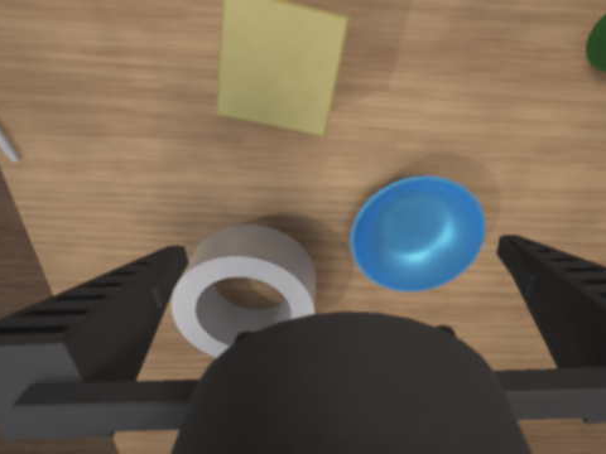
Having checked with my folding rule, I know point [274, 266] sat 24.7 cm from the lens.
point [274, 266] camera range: 24.7 cm.
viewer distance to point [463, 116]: 23.3 cm.
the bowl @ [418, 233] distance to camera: 27.3 cm.
